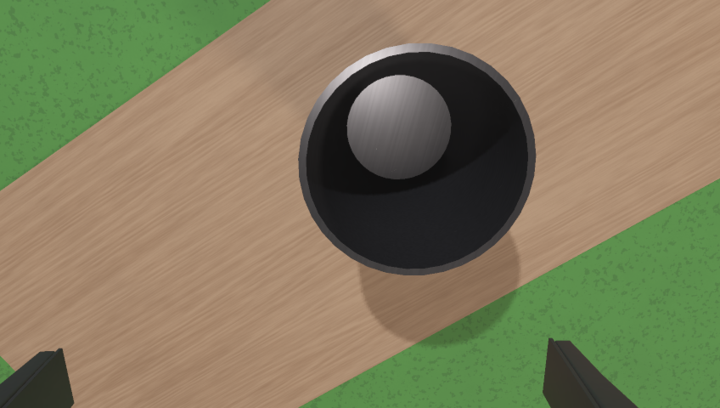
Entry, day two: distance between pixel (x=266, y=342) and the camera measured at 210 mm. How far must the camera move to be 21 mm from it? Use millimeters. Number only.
189
